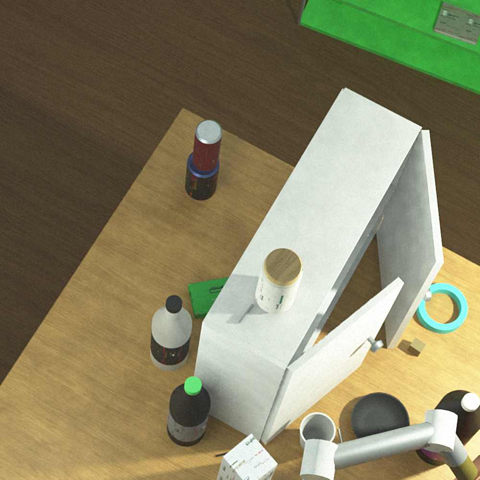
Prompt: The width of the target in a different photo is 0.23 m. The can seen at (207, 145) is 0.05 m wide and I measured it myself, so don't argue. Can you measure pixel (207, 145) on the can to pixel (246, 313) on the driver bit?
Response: 0.49 m

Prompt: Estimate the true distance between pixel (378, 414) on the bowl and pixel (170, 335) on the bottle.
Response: 0.47 m

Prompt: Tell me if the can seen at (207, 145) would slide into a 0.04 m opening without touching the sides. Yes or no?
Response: no

